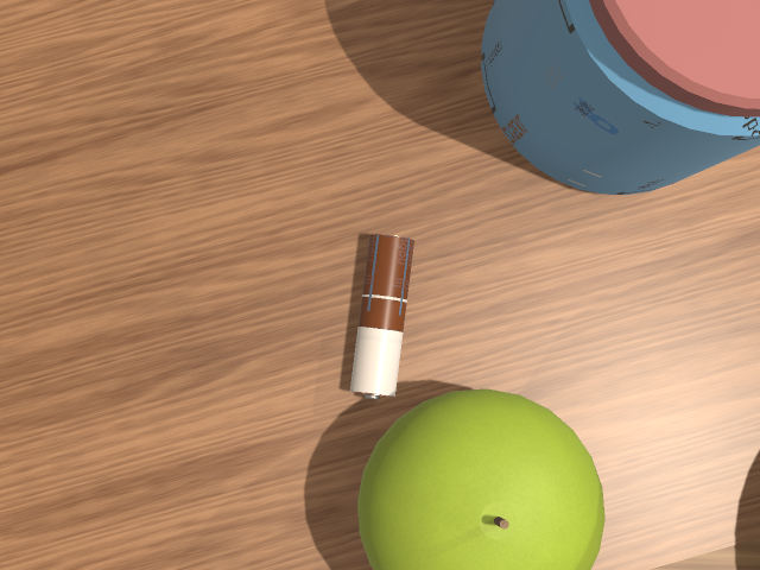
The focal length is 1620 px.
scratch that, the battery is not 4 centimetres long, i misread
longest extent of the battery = 5 centimetres
